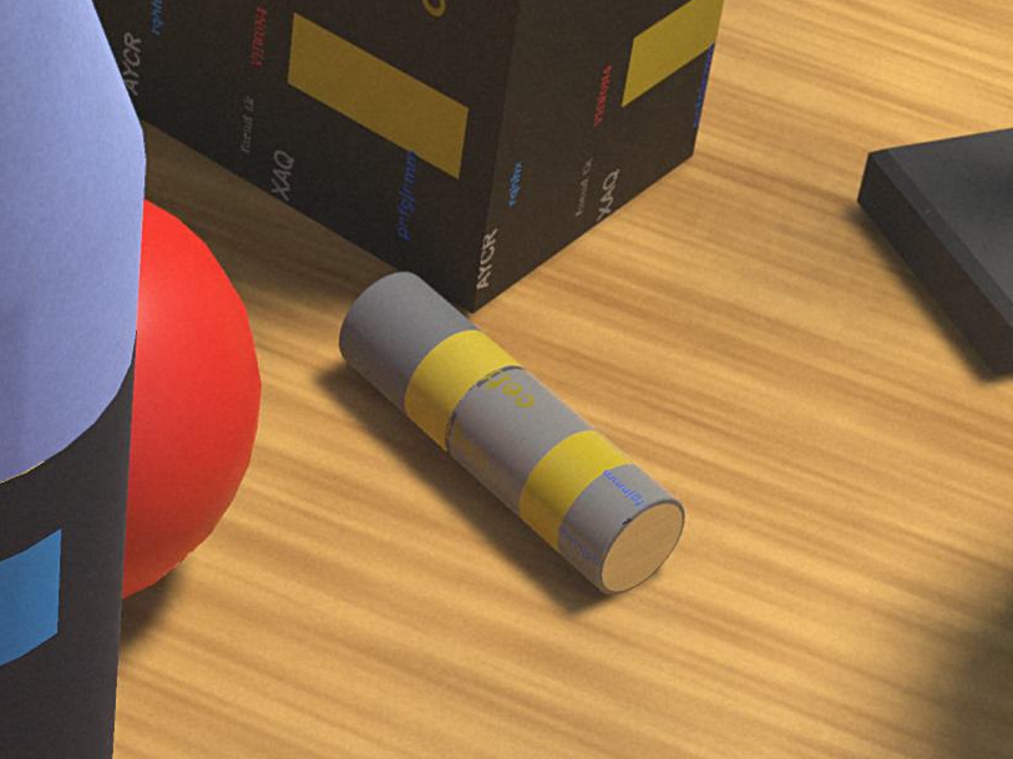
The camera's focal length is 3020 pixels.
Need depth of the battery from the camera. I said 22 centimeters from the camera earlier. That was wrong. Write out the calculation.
True size ≈ 1.8 cm
Edges: (473, 474), (547, 388)
Apparent size = sqrt((547 - 473)^2 + (474 - 388)^2) = 113 px
Distance from the camera = focal length * true size / apparent size = 3020 * 1.8 / 113 = 48.1 cm
